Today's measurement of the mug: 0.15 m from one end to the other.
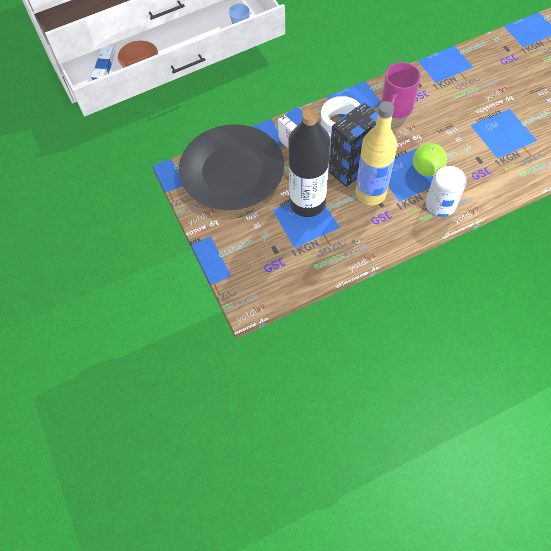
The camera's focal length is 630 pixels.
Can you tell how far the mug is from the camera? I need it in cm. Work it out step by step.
True size ≈ 15.0 cm (as stated)
Endpoints: (393, 117), (406, 62)
Size in the image = √((406 - 393)² + (117 - 62)²) = 57 px
Distance from the camera = focal length × true size / size in the image = 630 × 15.0 / 57 = 165.8 cm
